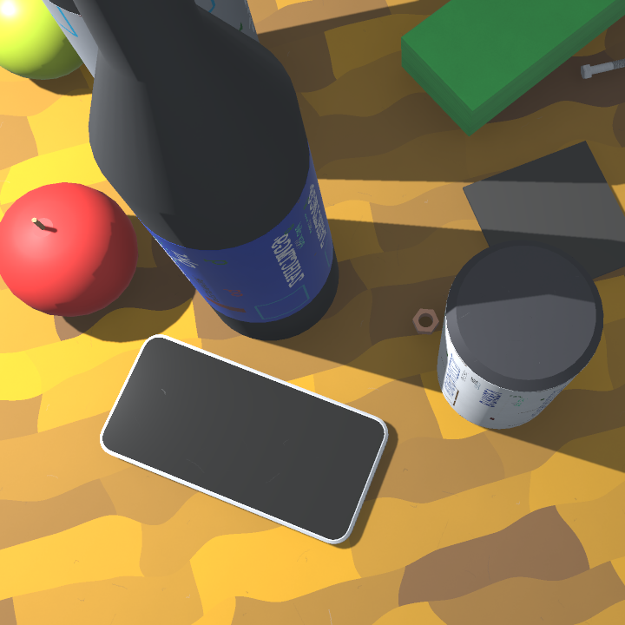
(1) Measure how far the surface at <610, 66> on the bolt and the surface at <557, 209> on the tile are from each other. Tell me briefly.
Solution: approx 3.9 inches
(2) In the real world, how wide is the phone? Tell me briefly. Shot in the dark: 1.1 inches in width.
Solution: I'd estimate 2.7 inches.
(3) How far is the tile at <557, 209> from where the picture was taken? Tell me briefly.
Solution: Around 19.3 inches.
